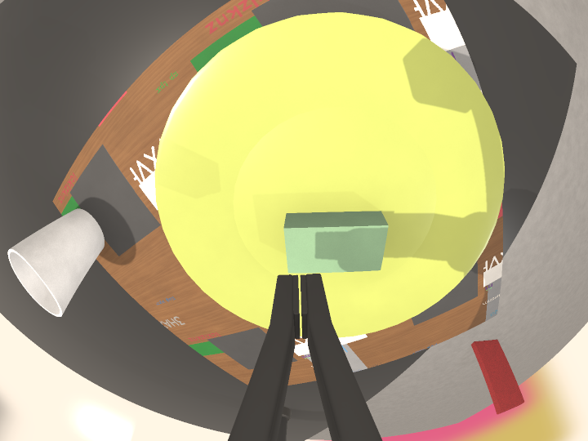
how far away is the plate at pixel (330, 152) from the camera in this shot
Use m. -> 0.148
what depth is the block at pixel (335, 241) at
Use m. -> 0.157
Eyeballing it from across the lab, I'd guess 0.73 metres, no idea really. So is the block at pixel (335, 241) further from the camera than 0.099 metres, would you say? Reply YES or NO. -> YES
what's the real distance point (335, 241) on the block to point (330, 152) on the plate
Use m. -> 0.056
